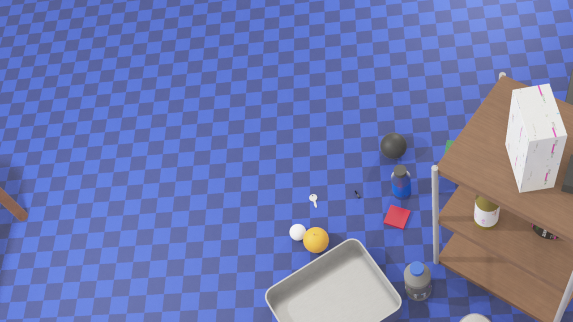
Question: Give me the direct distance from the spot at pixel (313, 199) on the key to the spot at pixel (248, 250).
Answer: 21 centimeters.

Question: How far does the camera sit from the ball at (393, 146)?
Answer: 183 centimeters.

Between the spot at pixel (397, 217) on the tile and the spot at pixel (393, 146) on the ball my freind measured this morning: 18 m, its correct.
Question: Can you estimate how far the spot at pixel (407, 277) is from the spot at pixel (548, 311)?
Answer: 31 centimeters.

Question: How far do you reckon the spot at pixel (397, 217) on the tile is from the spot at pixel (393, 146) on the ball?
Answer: That 18 m doesn't fit this picture. I'd estimate 18 centimeters.

